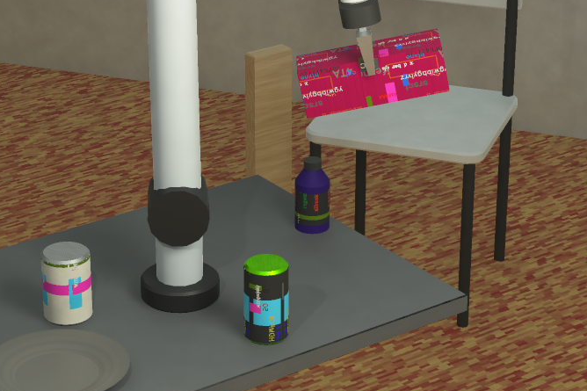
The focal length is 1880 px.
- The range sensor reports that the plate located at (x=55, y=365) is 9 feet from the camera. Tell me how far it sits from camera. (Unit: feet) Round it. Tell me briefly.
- 9 feet, as you mentioned.
